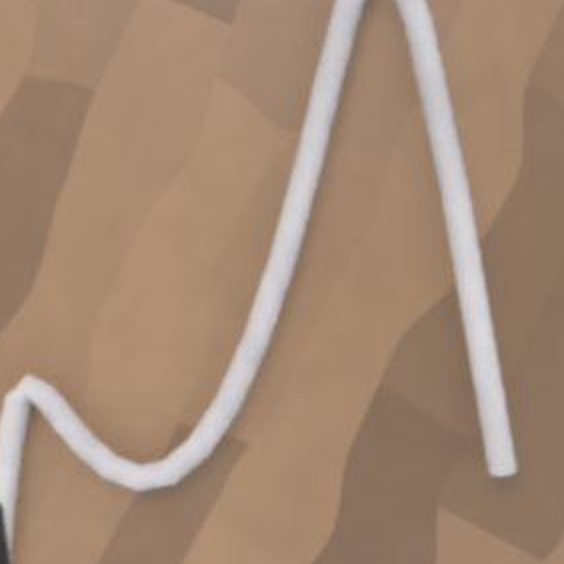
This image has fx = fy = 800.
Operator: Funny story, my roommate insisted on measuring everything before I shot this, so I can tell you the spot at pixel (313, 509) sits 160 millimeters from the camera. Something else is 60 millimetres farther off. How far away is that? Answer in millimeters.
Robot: 220
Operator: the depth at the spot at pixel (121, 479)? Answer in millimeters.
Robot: 160
